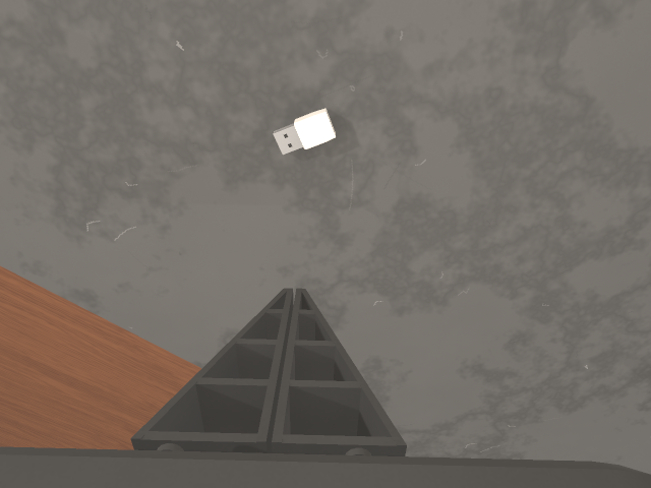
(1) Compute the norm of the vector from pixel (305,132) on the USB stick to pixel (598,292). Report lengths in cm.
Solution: Approx. 21.6 cm
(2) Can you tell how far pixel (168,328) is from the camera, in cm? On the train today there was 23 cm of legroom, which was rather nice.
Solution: Approx. 29.6 cm
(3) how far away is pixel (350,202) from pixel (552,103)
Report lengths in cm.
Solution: Approx. 11.4 cm
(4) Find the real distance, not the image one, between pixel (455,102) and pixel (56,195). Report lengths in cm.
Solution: Approx. 22.1 cm
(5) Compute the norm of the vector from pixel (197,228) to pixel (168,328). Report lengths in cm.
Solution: Approx. 8.6 cm
